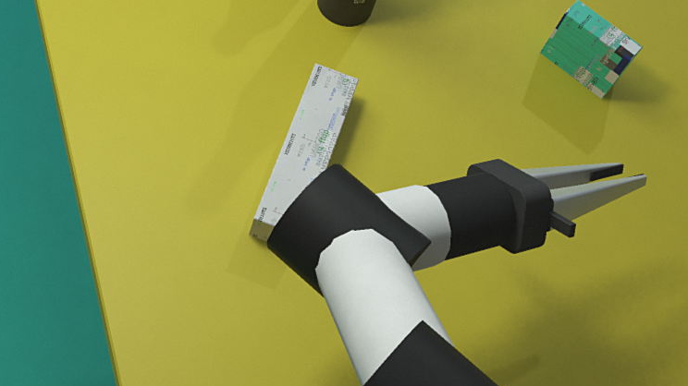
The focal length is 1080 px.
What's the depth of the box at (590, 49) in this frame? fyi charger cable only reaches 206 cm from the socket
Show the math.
Real span ≈ 8.1 cm
Opposite edges: (557, 24), (622, 73)
Apparent span = √((622 - 557)² + (73 - 24)²) = 81 px
Distance from the camera = focal length · real span / apparent span = 1080 · 8.1 / 81 = 108.0 cm
